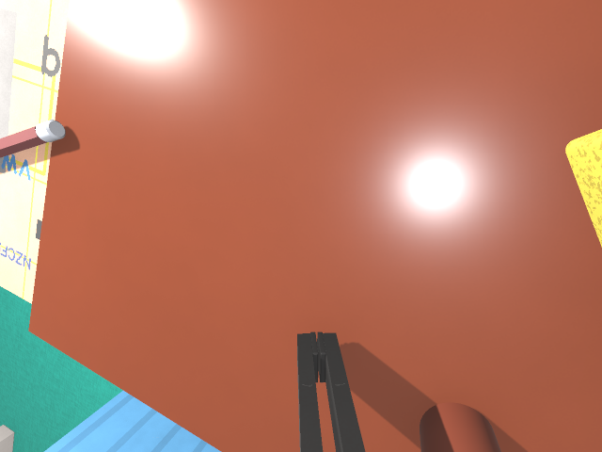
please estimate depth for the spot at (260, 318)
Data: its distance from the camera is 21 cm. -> The camera is 21 cm from the spot at (260, 318).
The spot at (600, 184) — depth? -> Depth: 13 cm.
